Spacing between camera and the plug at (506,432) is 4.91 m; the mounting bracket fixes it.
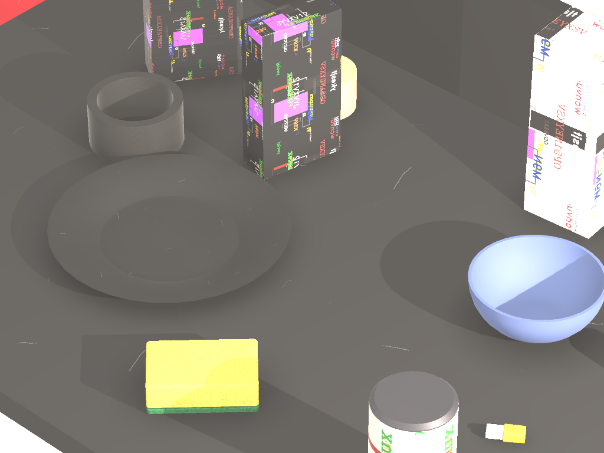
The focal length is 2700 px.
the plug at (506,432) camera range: 4.91 m
